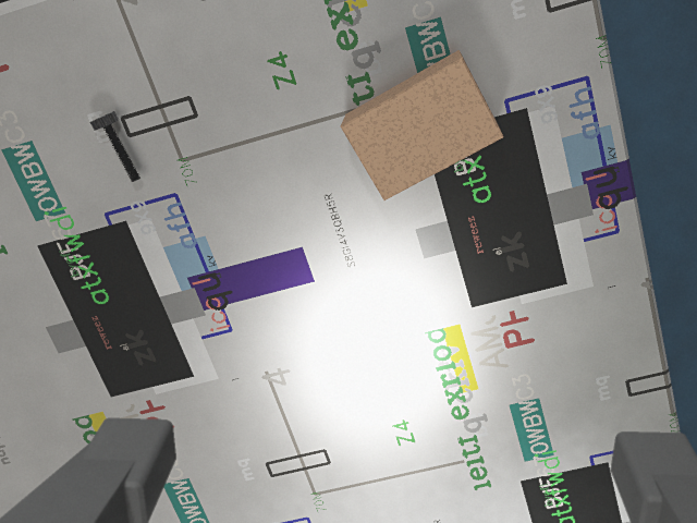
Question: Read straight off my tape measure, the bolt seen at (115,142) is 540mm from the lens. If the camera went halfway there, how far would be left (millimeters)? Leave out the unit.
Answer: 270

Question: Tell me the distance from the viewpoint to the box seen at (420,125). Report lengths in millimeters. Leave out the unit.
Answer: 487

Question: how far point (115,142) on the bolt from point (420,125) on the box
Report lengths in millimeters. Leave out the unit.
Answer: 211

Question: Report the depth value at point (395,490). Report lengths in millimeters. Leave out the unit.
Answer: 643

